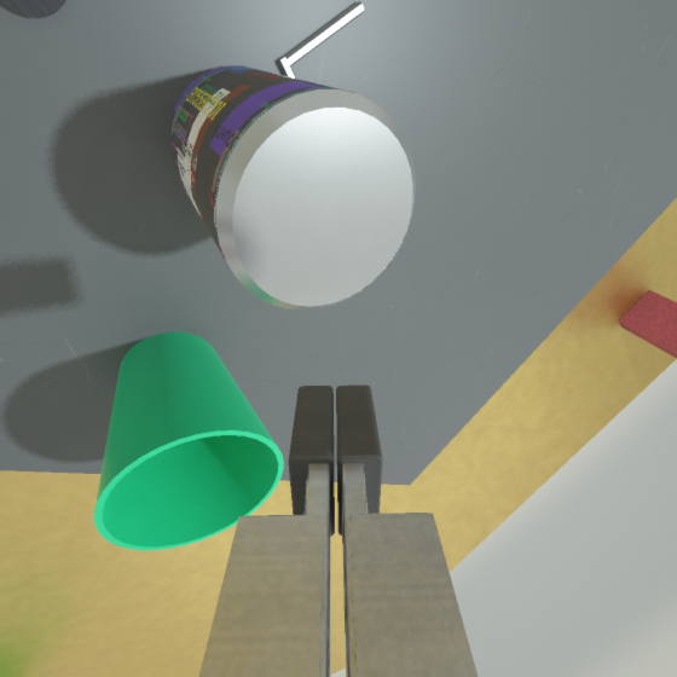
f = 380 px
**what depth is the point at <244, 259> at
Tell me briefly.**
It's roughly 4.8 in from the lens.

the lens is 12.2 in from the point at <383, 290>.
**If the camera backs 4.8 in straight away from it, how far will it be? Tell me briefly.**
That comes to 17 in.

